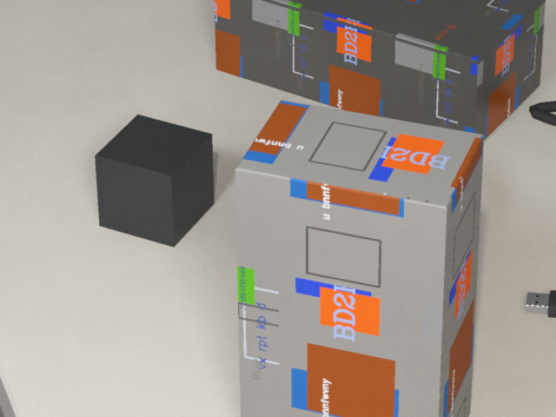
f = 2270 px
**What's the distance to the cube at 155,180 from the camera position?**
approximately 1.242 m

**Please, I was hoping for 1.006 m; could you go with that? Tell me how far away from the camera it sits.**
approximately 1.242 m

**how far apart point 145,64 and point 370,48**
approximately 0.162 m

